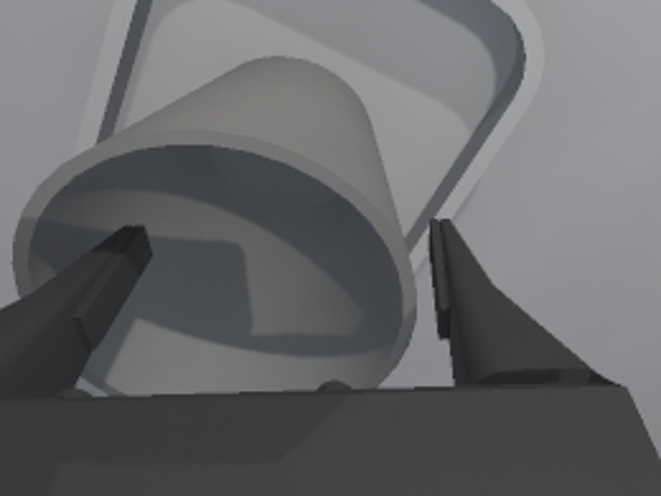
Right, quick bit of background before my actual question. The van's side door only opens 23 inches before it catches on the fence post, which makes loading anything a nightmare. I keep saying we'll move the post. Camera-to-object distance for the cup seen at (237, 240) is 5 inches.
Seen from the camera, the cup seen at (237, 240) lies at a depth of 5 inches.
